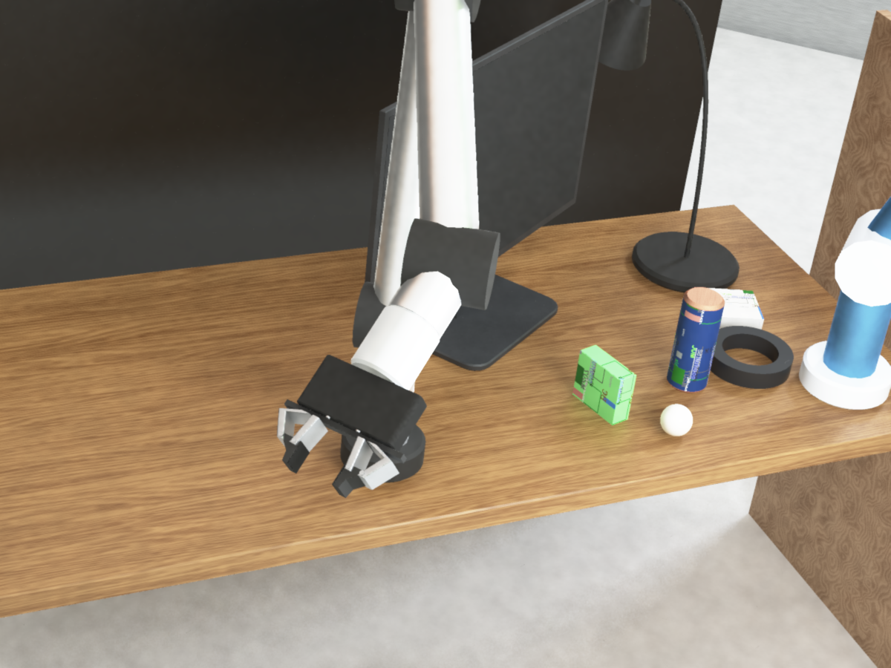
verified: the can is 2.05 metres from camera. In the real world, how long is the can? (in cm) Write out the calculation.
Distance ≈ 205.0 cm, as given
Edges: (684, 392), (706, 288)
Apparent span = sqrt((706 - 684)^2 + (392 - 288)^2) = 106 px
Focal length ≈ 1680 px
Physical span = distance * apparent span / focal length = 205.0 * 106 / 1680 = 12.9 cm
